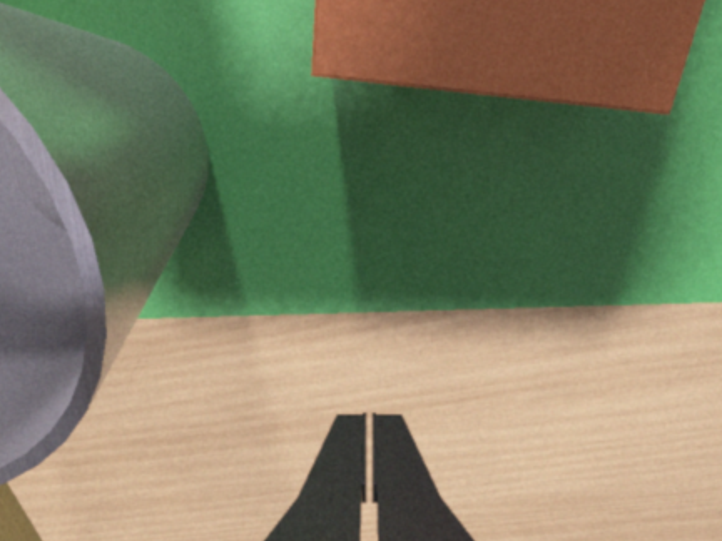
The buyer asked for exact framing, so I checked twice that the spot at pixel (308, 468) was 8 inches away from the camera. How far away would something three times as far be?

24 inches

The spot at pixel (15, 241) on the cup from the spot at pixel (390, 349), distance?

5 inches

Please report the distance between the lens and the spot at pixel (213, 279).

7 inches

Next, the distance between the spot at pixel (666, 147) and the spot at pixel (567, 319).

2 inches

